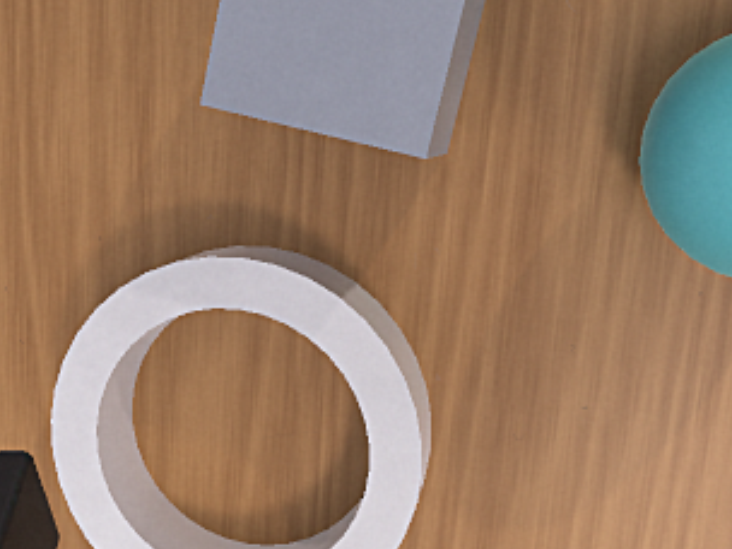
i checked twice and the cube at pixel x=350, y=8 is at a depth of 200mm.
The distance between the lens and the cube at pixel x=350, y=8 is 200mm.
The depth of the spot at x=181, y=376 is 274mm.
